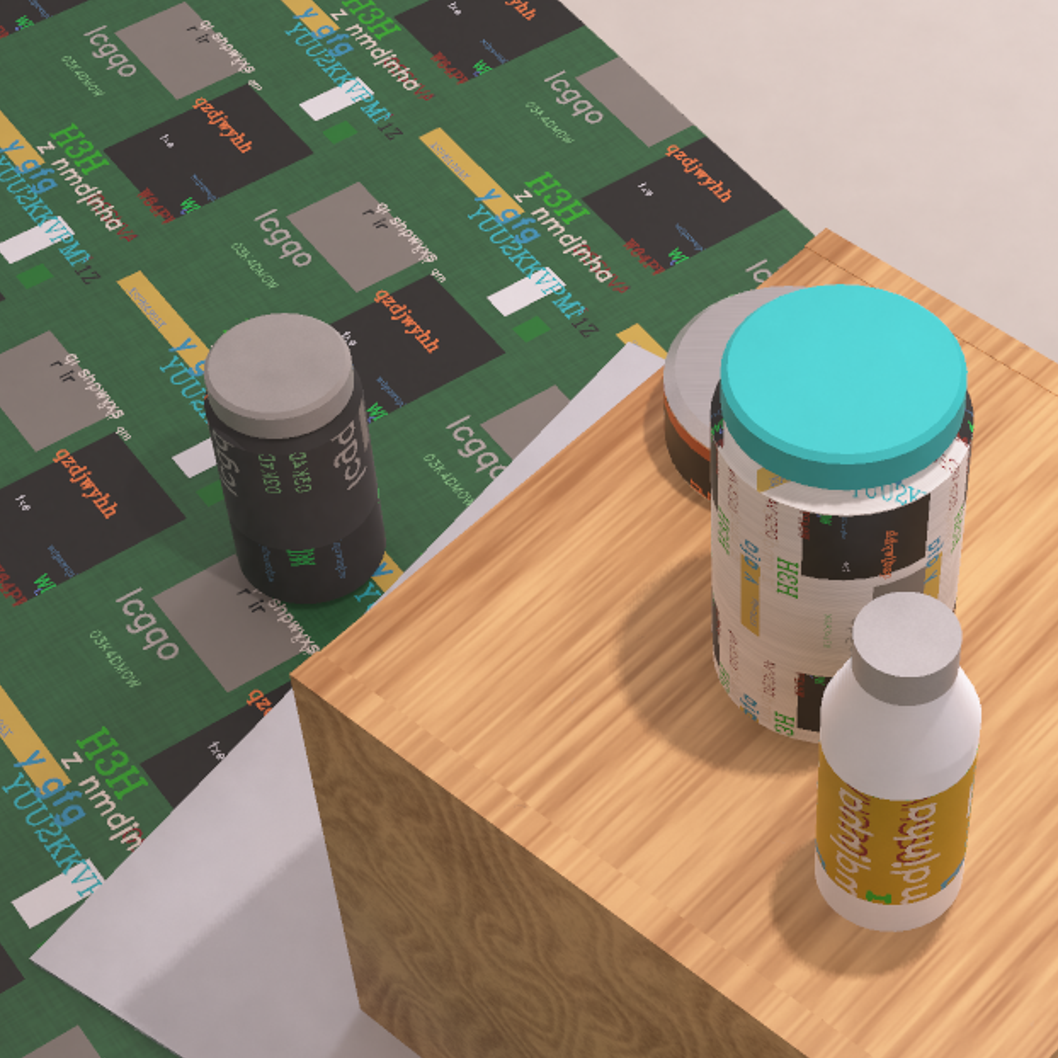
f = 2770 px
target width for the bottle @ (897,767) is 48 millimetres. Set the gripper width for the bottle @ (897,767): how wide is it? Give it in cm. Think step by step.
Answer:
Distance ≈ 78.6 cm
Endpoints: (818, 757), (974, 765)
Span in the image = √((974 - 818)² + (765 - 757)²) = 156 px
Physical span = distance · span in the image / focal length = 78.6 · 156 / 2770 = 4.4 cm
